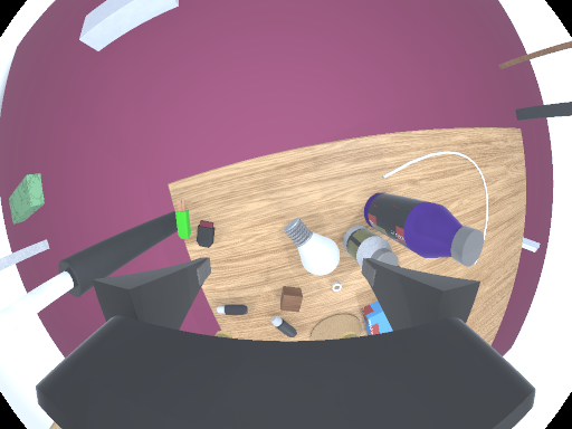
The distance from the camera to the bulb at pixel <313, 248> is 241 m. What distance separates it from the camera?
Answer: I think there's been a mix-up: it looks like 241 millimeters, not 241 m.
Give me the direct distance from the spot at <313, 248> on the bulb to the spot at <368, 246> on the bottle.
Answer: About 64 millimeters.
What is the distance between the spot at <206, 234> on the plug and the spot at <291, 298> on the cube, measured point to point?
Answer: About 144 millimeters.
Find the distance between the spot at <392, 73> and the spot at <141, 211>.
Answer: About 1959 millimeters.
